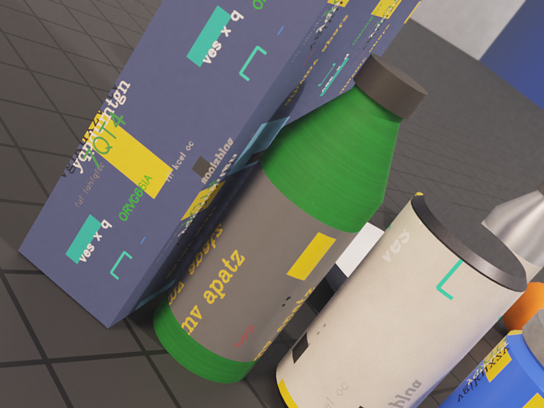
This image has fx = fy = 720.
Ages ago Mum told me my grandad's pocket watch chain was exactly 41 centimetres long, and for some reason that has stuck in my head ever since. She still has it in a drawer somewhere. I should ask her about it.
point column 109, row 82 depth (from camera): 57.9 centimetres
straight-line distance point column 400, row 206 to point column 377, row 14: 44.6 centimetres
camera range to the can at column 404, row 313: 31.9 centimetres
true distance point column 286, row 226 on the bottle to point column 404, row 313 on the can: 6.6 centimetres
